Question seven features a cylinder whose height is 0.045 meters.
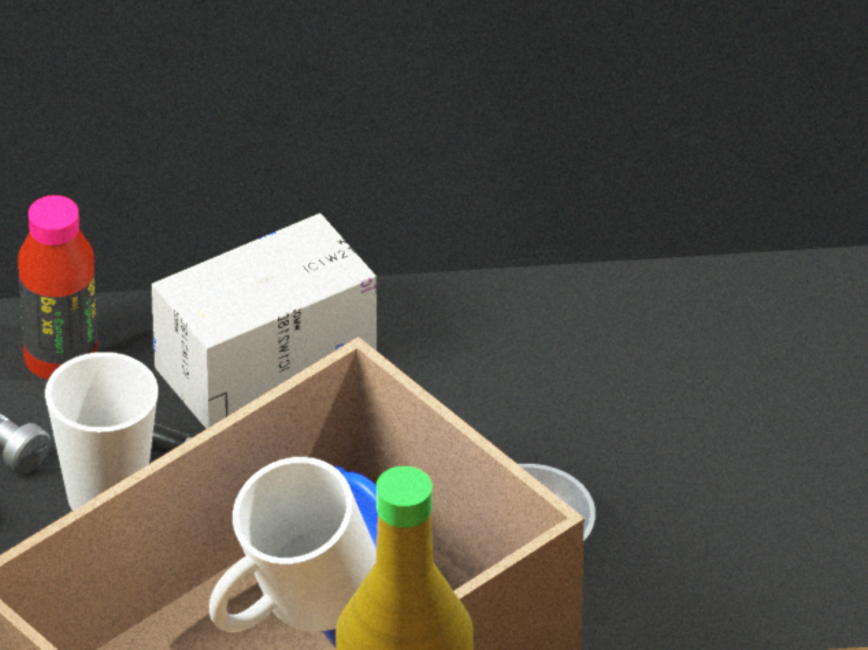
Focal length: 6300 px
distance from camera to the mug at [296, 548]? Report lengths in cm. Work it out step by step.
Real size: about 7.9 cm
Edges: (239, 537), (370, 570)
Size in the image = sqrt((370 - 239)^2 + (570 - 537)^2) = 135 px
Distance from the camera = focal length * real size / size in the image = 6300 * 7.9 / 135 = 368.7 cm
